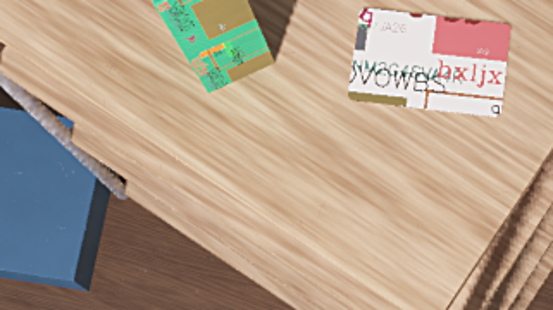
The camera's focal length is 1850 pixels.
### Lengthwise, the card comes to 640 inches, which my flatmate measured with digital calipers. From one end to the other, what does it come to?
Roughly 3.4 inches. The 640 inches figure must have the wrong number or unit.

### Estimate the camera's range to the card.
41 inches.

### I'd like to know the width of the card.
2.1 inches.

